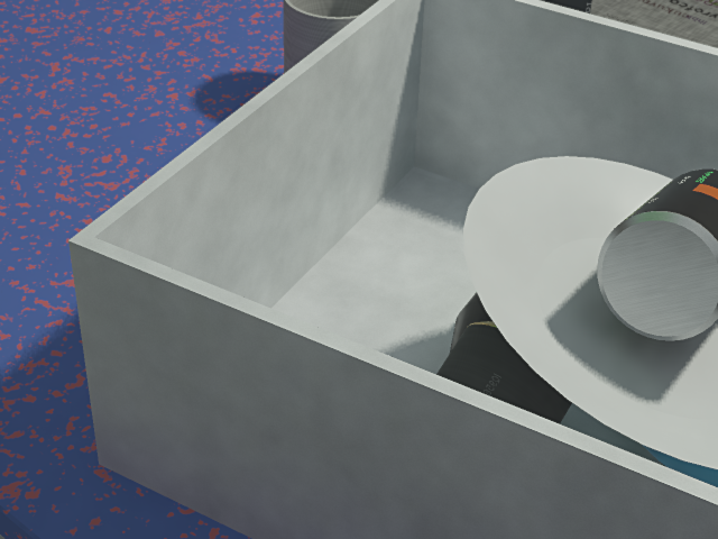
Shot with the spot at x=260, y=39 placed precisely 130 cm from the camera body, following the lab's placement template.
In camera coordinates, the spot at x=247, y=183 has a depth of 87 cm.
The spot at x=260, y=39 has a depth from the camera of 130 cm.
